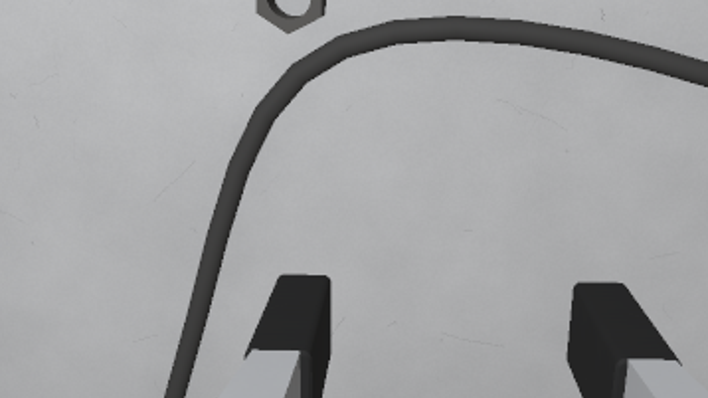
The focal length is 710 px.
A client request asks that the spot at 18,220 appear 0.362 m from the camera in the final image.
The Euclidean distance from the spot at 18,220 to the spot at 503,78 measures 0.142 m.
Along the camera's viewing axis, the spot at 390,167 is 0.194 m out.
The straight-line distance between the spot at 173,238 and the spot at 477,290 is 0.089 m.
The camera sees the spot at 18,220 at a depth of 0.211 m.
